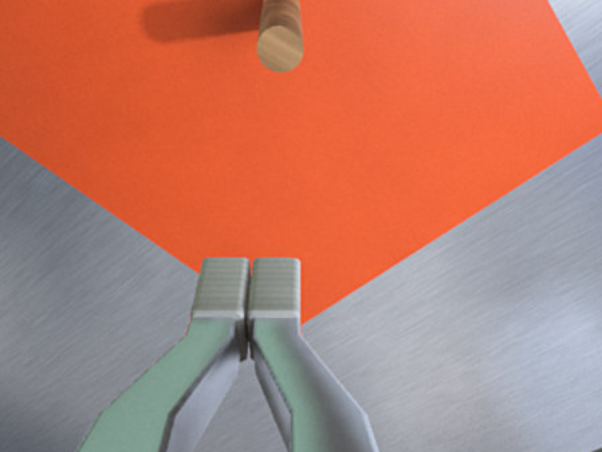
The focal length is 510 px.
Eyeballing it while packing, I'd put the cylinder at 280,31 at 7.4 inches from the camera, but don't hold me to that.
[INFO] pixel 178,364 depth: 3.5 inches
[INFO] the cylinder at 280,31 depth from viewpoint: 10 inches
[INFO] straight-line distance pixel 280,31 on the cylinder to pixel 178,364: 8.1 inches
